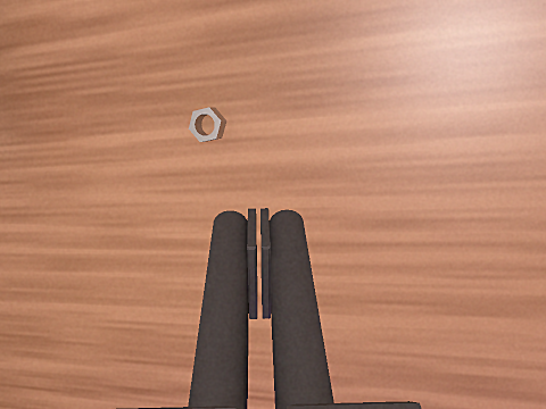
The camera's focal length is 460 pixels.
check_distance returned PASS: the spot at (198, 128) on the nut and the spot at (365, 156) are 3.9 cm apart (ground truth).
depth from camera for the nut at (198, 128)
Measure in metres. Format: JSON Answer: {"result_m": 0.107}
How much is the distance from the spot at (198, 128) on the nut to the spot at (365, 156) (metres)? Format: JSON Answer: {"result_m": 0.039}
